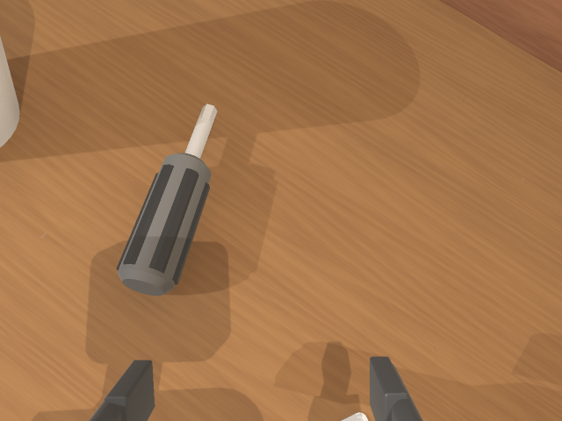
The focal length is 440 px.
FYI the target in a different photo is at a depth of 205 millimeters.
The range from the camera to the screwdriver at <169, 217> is 184 millimeters.
